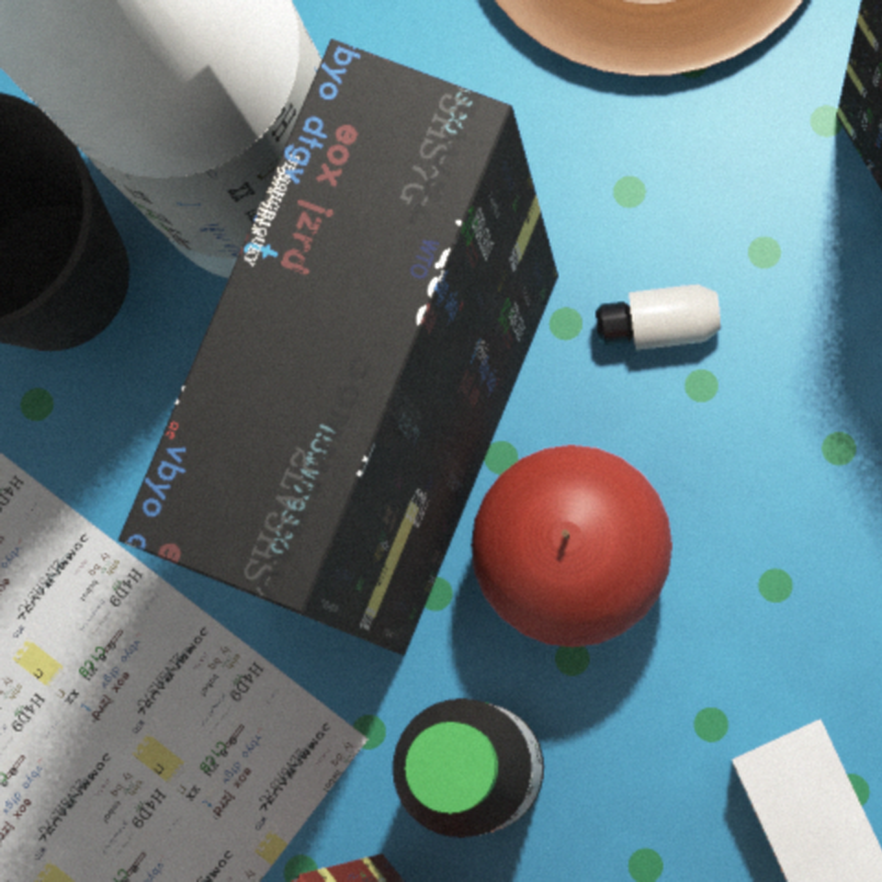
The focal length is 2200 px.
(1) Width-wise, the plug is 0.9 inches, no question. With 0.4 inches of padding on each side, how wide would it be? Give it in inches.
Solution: 1.7 inches
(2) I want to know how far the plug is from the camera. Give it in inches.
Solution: about 34.7 inches
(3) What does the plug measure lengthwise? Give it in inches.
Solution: about 1.9 inches
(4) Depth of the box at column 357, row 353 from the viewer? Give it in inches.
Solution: about 26.3 inches
